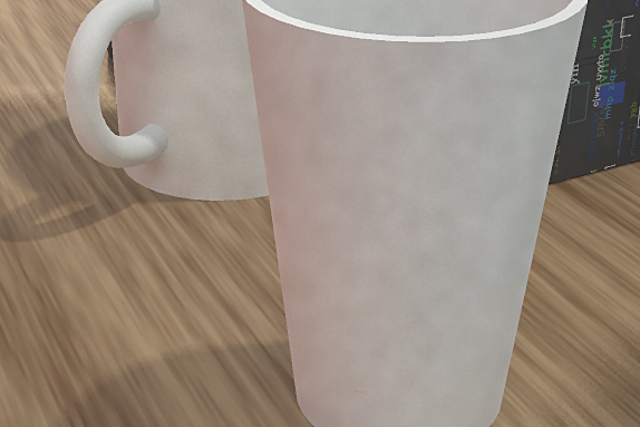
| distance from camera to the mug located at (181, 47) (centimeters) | 38 |
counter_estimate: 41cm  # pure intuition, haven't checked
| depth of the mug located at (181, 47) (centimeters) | 38 |
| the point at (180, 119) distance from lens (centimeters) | 40 |
